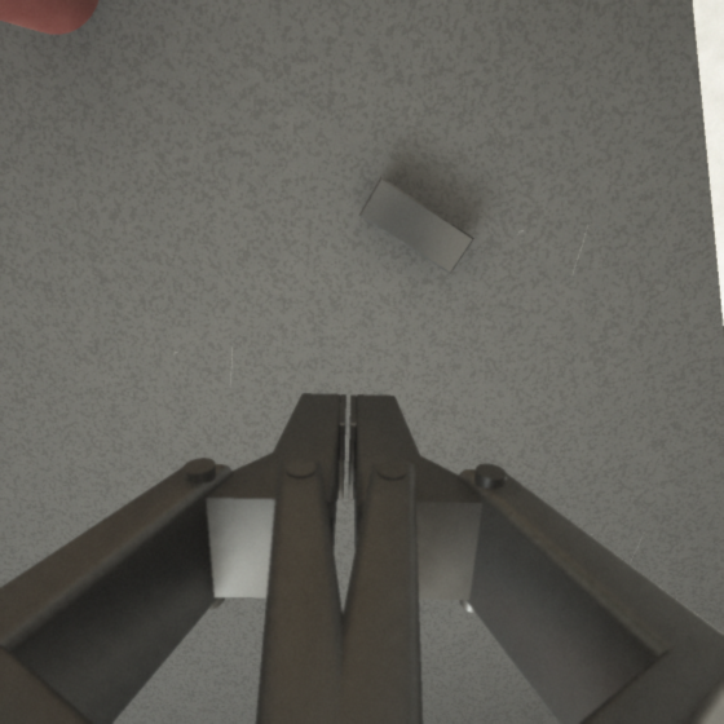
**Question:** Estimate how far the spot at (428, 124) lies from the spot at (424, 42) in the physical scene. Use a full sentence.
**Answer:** A string stretched from the spot at (424, 42) to the spot at (428, 124) would measure 3.9 cm.

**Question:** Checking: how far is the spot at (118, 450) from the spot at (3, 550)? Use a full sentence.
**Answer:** The straight-line distance between the spot at (118, 450) and the spot at (3, 550) is 14.6 cm.

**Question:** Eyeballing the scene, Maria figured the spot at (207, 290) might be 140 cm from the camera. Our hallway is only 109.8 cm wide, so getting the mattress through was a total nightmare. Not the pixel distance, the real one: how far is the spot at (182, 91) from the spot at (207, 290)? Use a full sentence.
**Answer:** Going straight from the spot at (182, 91) to the spot at (207, 290) covers 10.9 cm.

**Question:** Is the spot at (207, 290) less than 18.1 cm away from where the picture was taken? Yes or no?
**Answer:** No

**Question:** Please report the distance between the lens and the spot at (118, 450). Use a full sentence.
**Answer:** The distance from the camera to the spot at (118, 450) is 31.5 cm.

